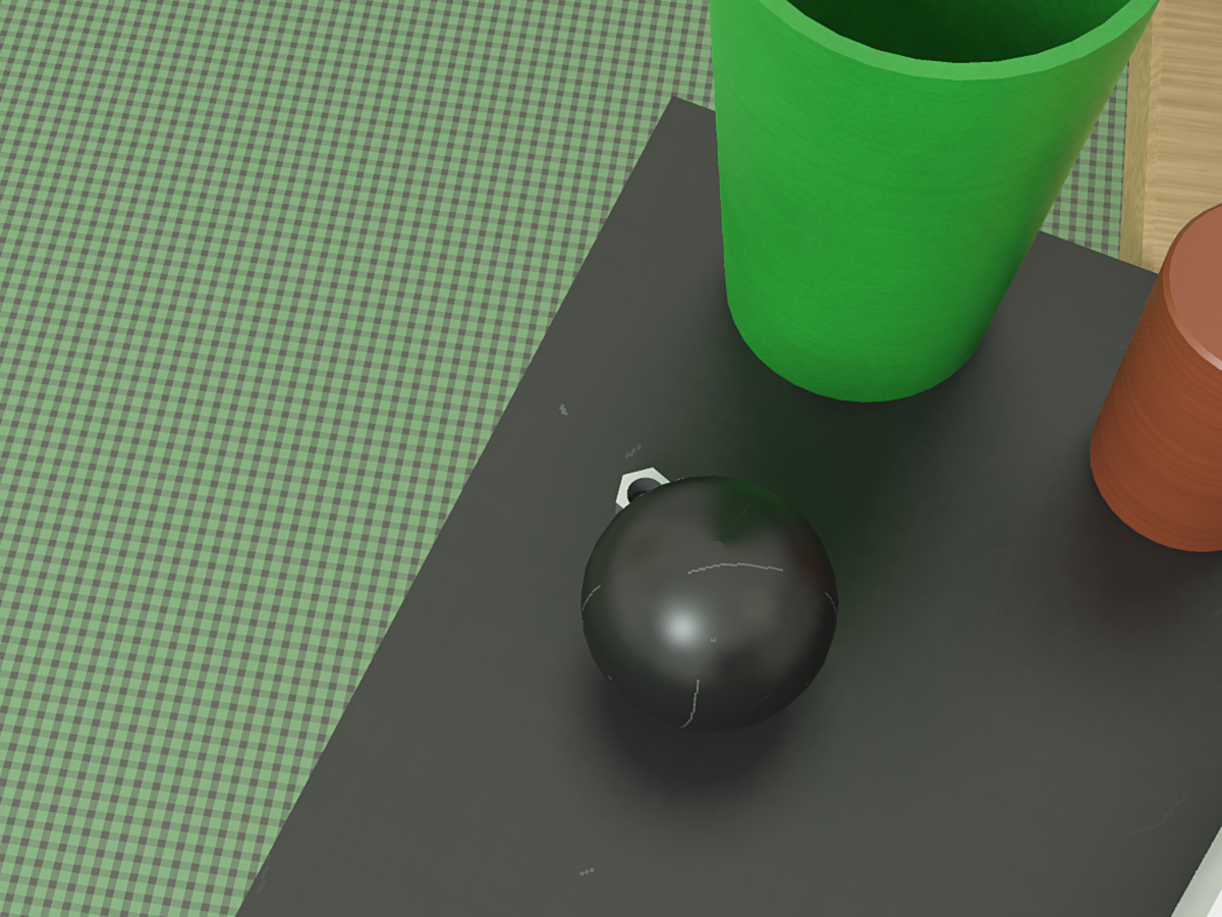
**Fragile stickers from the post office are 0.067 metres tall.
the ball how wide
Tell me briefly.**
It's about 0.042 metres across.

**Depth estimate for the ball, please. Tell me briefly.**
About 0.37 metres from the camera.

